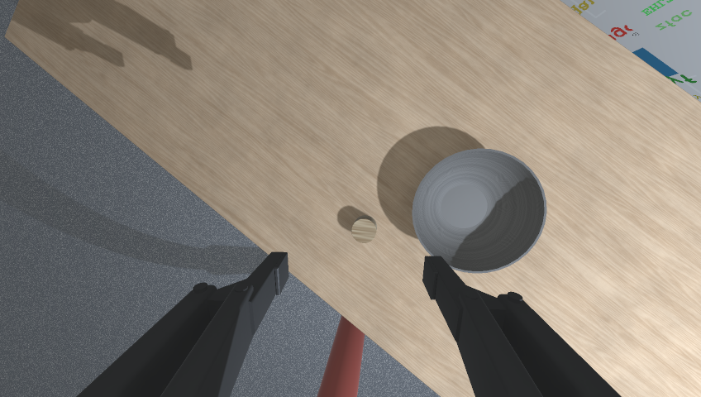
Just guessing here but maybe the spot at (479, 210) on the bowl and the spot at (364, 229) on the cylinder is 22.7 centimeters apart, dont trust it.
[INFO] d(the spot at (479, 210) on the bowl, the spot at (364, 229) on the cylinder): 18.7 centimeters
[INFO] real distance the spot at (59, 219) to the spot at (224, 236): 123.9 centimeters
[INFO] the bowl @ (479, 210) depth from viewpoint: 38.7 centimeters
